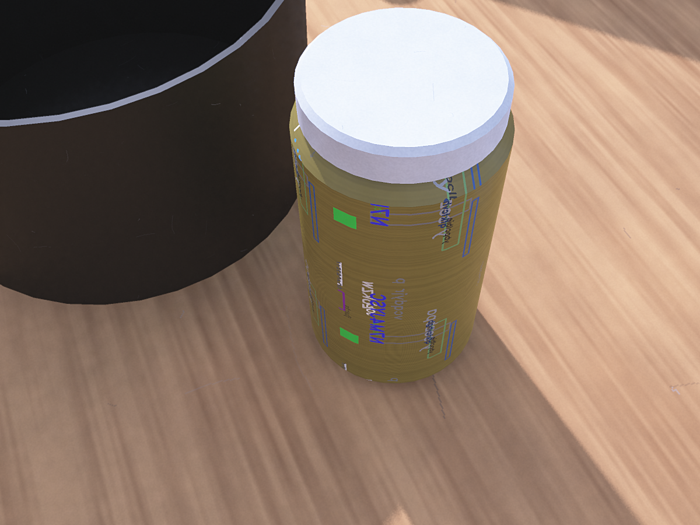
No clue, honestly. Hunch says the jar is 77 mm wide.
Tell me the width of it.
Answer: 67 mm
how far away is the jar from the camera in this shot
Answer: 223 mm
